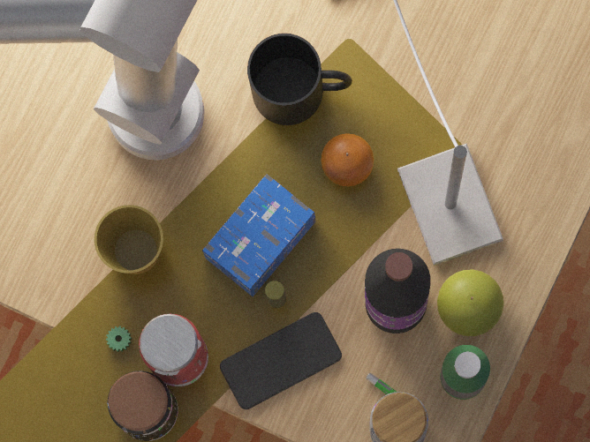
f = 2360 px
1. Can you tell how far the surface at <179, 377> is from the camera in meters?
I'd estimate 2.79m.
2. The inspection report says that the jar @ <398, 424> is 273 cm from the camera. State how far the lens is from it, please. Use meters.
2.73m, as you mentioned.
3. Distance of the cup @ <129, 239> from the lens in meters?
2.92m.
